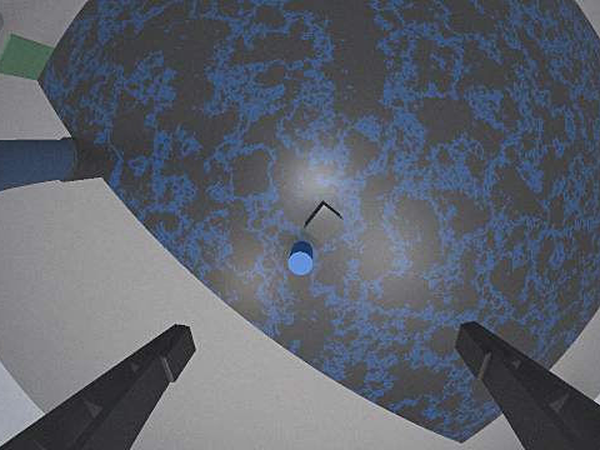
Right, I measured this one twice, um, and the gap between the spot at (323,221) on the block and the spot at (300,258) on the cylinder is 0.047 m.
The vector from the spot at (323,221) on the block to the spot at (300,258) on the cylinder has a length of 0.047 m.
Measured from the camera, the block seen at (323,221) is 0.287 m away.
